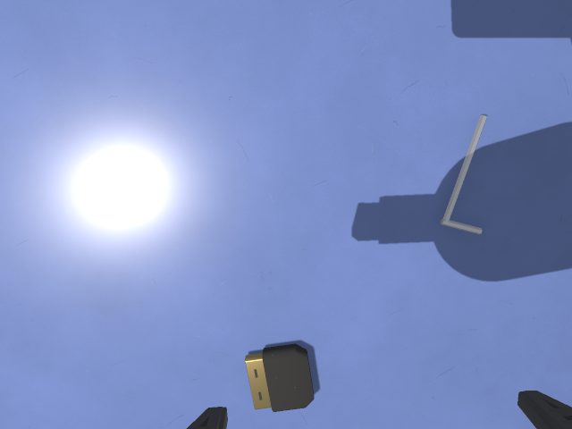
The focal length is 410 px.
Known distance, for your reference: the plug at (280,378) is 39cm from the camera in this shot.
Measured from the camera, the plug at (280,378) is 39cm away.
